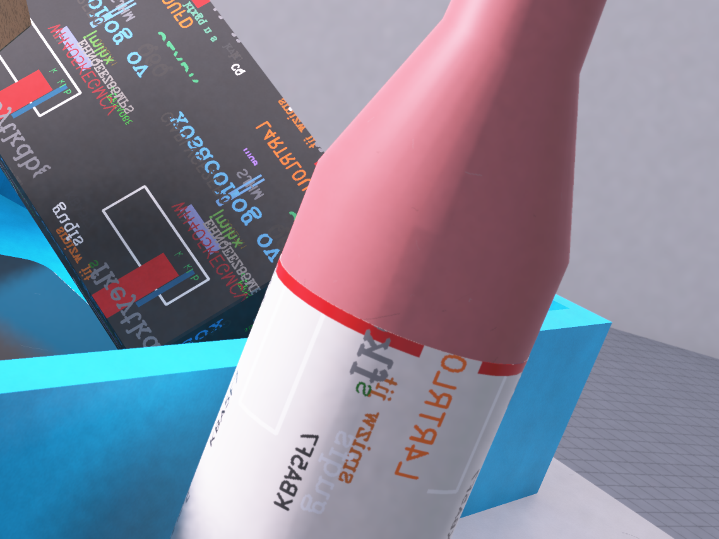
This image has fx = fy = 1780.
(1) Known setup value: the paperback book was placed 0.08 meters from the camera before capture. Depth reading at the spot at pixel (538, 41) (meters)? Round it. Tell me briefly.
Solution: That's 0.37 meters.
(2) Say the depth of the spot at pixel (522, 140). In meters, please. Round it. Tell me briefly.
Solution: About 0.37 meters.
